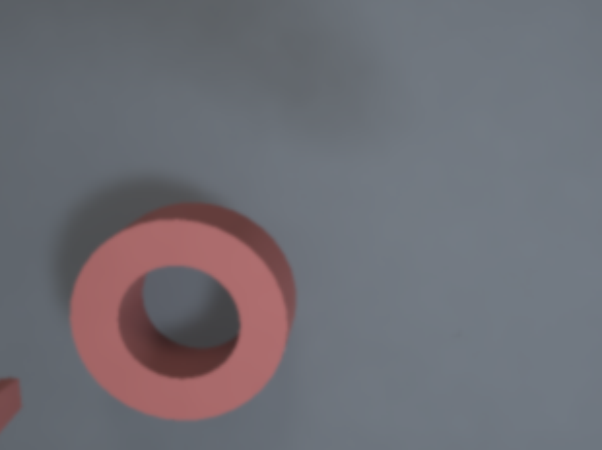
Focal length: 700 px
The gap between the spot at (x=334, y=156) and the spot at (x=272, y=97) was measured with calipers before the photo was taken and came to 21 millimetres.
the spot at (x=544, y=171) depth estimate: 171 millimetres
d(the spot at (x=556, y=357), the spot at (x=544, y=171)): 52 millimetres
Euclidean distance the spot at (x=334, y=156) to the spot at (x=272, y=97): 21 millimetres
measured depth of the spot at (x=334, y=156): 177 millimetres
